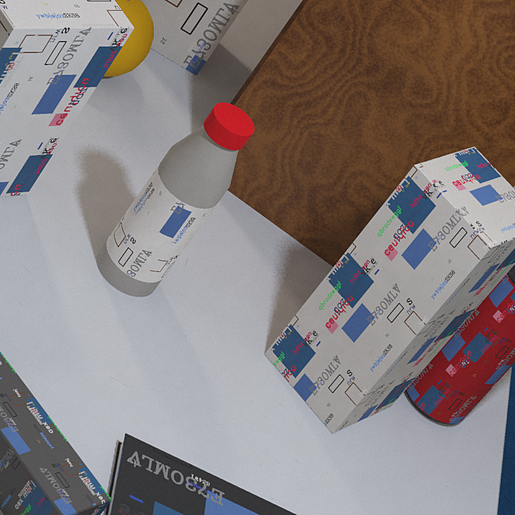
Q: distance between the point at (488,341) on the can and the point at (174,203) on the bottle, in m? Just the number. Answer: 0.24
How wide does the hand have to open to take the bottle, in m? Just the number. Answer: 0.05
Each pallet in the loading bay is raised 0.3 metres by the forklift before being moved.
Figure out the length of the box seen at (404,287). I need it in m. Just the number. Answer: 0.2
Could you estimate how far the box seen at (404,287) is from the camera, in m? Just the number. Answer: 1.33
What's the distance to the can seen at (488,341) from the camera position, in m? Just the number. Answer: 1.4
